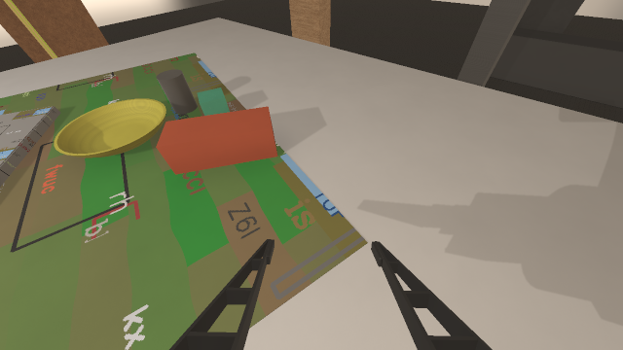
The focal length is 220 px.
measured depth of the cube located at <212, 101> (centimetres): 30
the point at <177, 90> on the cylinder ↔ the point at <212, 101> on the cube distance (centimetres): 6
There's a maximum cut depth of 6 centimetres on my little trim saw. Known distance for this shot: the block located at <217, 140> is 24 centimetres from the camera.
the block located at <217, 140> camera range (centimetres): 24
